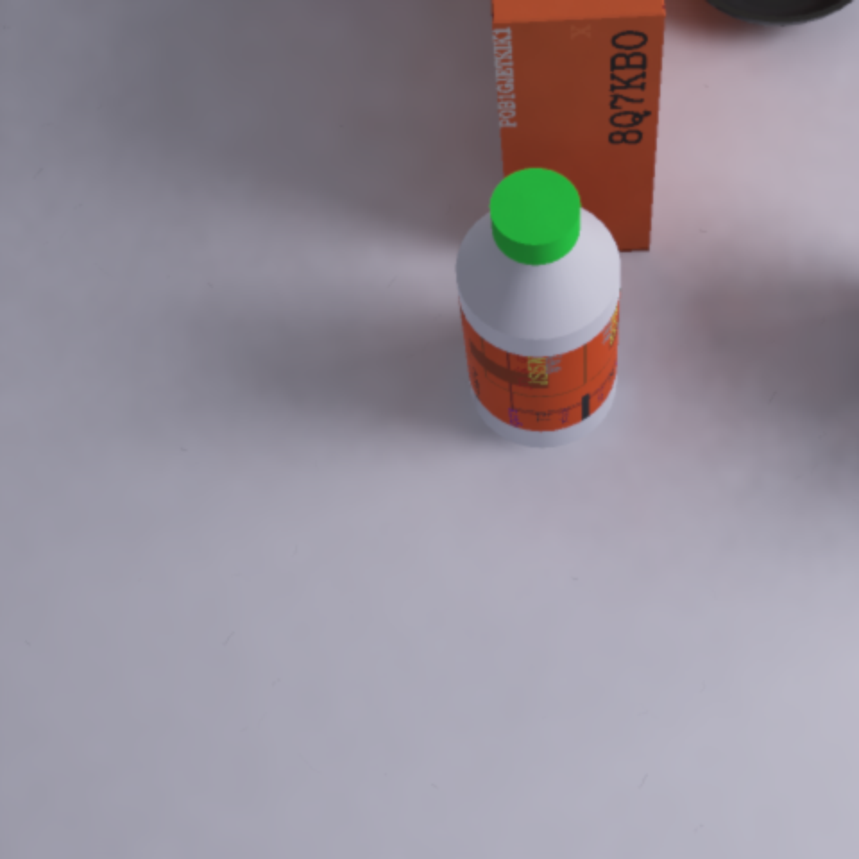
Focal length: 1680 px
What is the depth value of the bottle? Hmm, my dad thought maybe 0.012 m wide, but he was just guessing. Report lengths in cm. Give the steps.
Real span ≈ 5.5 cm
Opposite edges: (460, 307), (618, 307)
Span in pixels = 618 − 460 = 158 px
Distance from the camera = focal length × real span / span in pixels = 1680 × 5.5 / 158 = 58.5 cm
